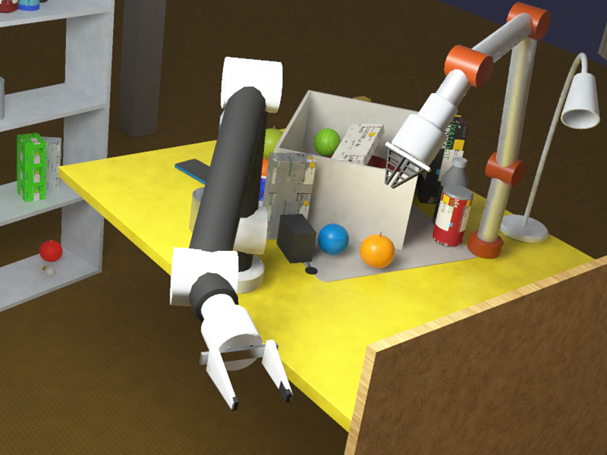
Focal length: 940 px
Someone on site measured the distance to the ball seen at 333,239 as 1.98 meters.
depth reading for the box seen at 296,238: 1.94 meters
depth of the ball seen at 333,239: 1.98 meters
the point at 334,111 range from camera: 2.41 meters
